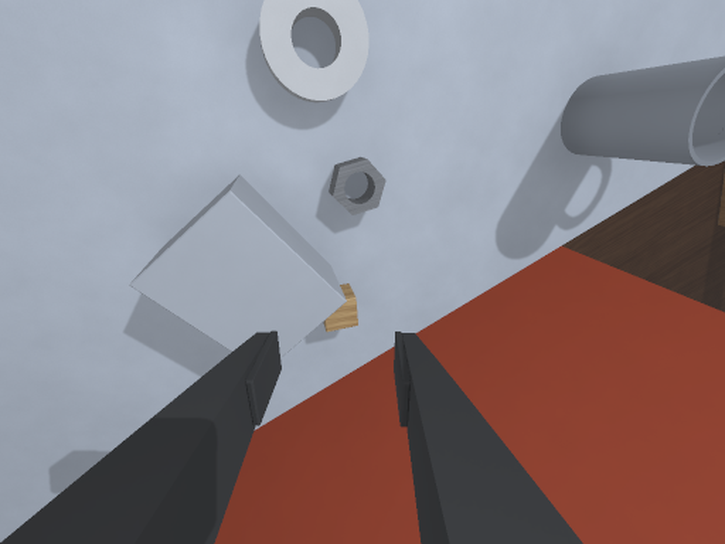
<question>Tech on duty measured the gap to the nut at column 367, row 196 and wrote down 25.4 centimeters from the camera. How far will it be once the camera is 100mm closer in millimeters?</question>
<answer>It works out to 154mm.</answer>
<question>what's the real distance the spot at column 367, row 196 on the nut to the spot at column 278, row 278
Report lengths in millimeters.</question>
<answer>It comes to 102mm.</answer>
